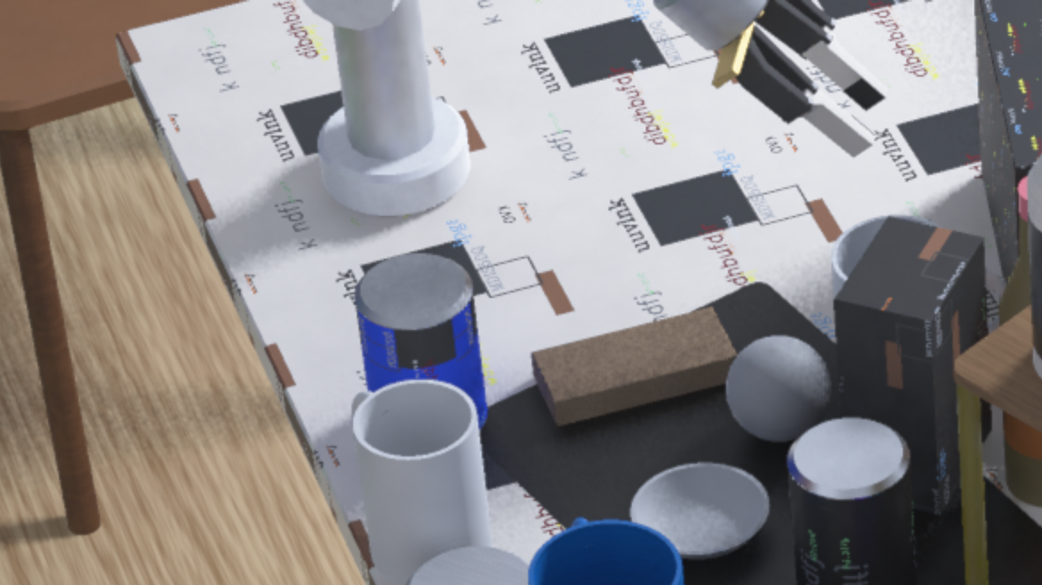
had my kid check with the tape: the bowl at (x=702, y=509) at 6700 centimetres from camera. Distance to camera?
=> 6700 centimetres can't be right. It looks like about 363 centimetres.
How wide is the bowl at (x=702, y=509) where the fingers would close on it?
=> 9 centimetres
